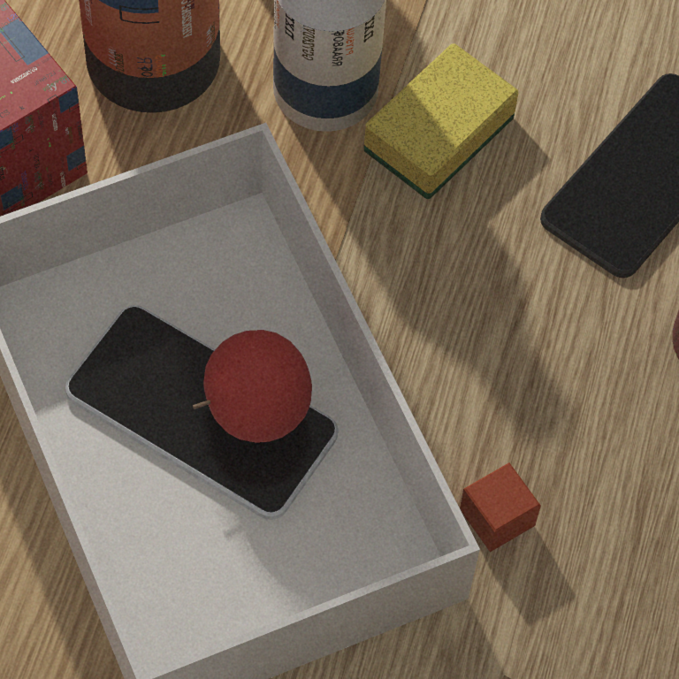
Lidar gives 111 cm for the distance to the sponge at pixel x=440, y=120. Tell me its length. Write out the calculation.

Distance: about 111.0 cm (as stated)
Opposite edges: (389, 169), (491, 70)
Size in pixels = sqrt((491 - 389)^2 + (169 - 70)^2) = 142 px
Focal length: about 2260 px
Real size = distance * size in pixels / focal length = 111.0 * 142 / 2260 = 7.0 cm
